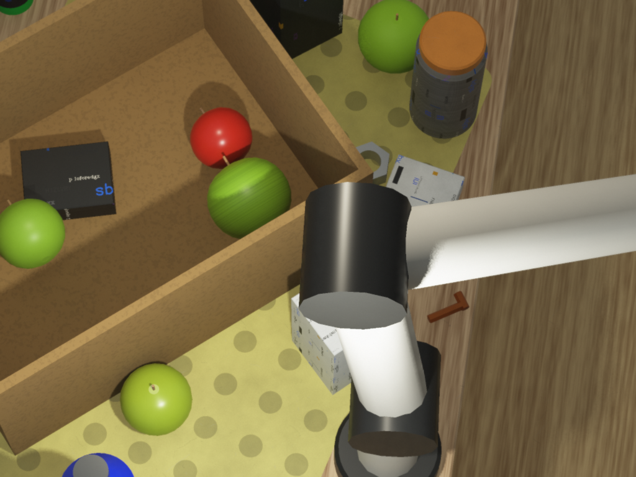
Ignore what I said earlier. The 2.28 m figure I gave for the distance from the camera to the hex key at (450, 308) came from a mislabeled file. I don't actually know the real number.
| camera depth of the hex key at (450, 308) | 1.94 m |
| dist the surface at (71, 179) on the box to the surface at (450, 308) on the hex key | 0.39 m |
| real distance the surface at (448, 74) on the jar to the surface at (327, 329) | 0.27 m |
